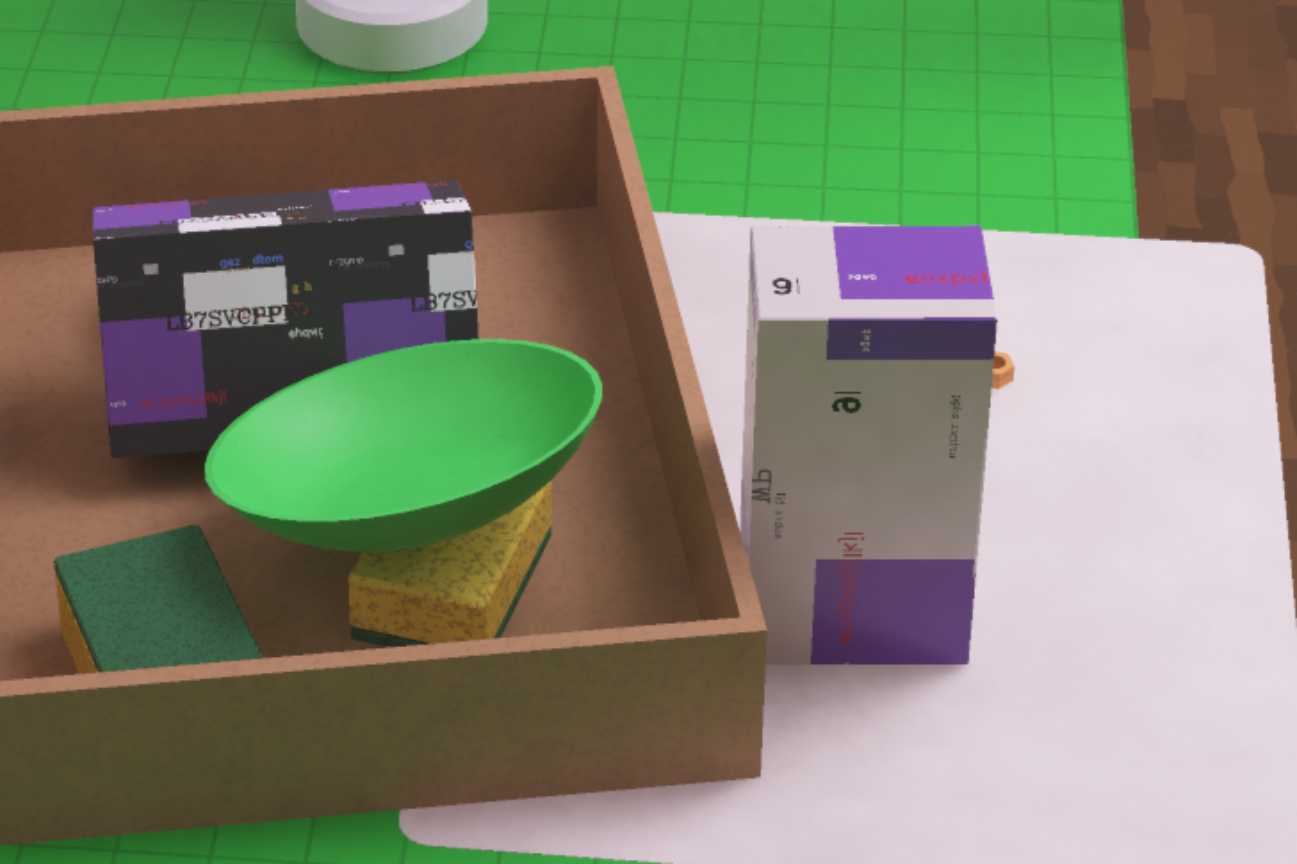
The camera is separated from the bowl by 1.55 m.
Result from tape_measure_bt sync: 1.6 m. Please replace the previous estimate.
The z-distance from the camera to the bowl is 1.6 m.
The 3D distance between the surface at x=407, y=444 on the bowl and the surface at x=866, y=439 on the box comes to 0.22 m.
